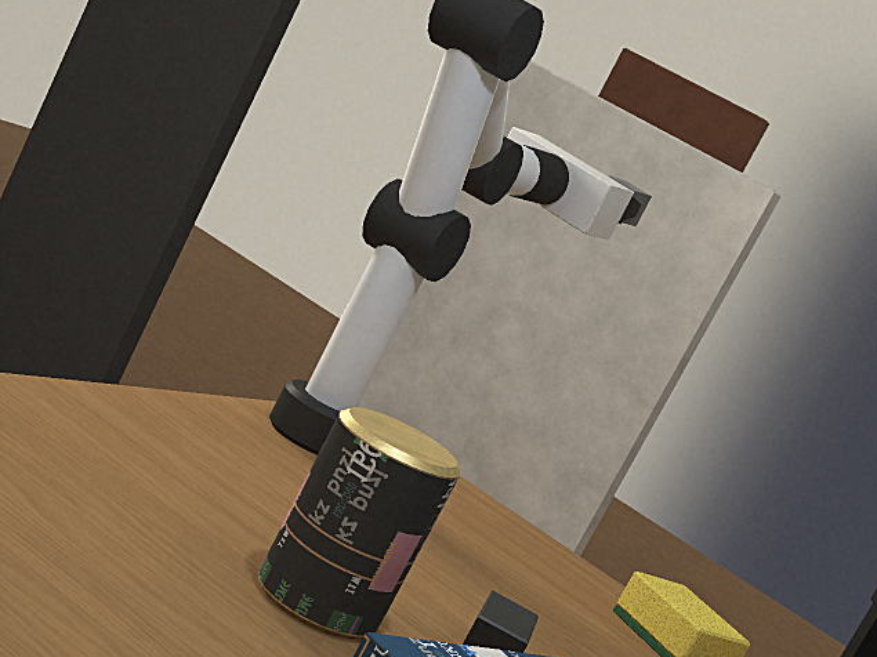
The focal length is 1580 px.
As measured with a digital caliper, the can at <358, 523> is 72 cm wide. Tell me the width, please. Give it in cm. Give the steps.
72 cm can't be right, so I'll go by the picture.
Distance from the camera ≈ 85.7 cm
Opposite edges: (299, 494), (416, 556)
Size in the image = √((416 - 299)² + (556 - 494)²) = 132 px
Physical size = distance from the camera · size in the image / focal length = 85.7 · 132 / 1580 = 7.2 cm
